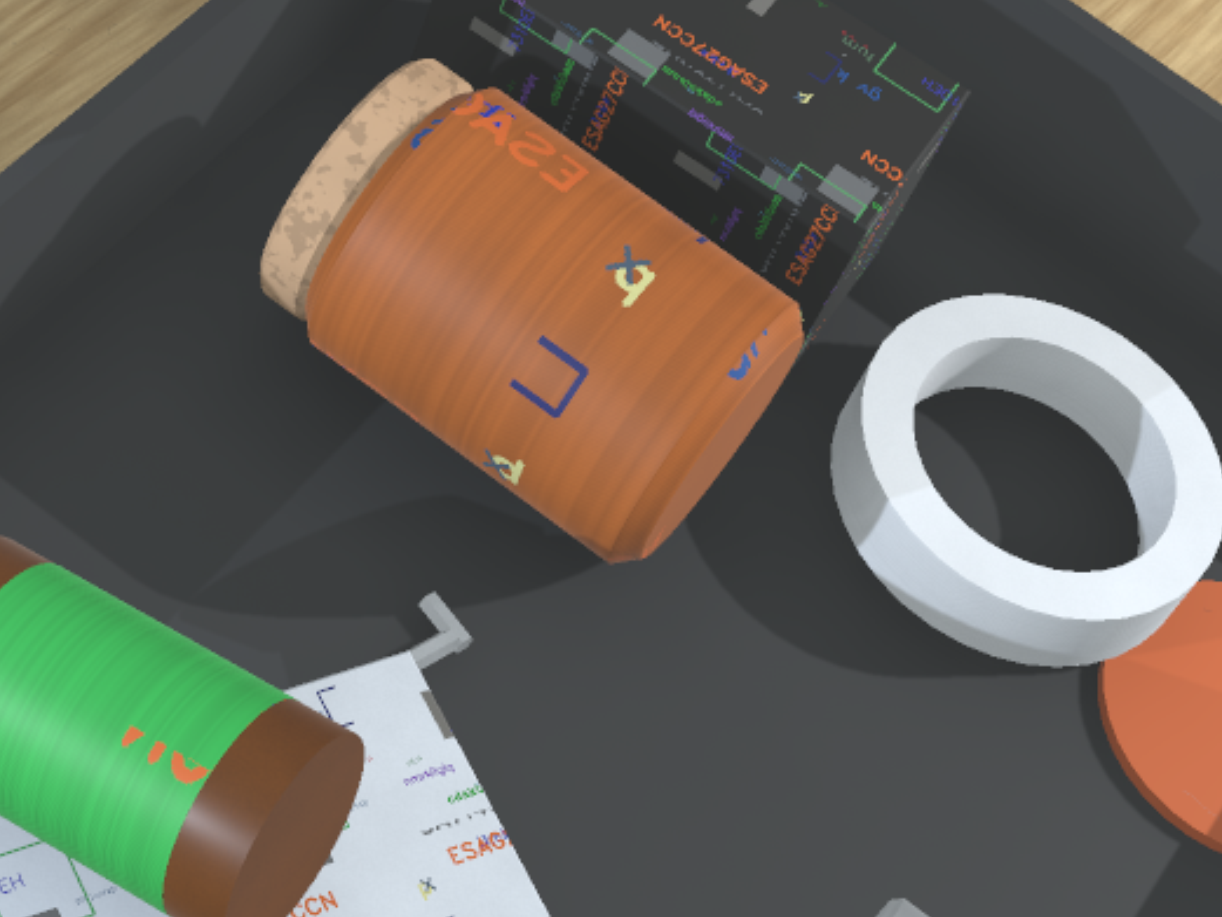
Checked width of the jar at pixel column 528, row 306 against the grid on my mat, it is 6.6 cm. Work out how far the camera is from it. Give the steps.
Physical size = 6.6 cm (your figure)
Edges: (432, 433), (618, 174)
Size in pixels = √((618 − 432)² + (433 − 174)²) = 319 px
Focal length ≈ 3160 px
Distance = focal length × physical size / size in pixels = 3160 × 6.6 / 319 = 65.4 cm
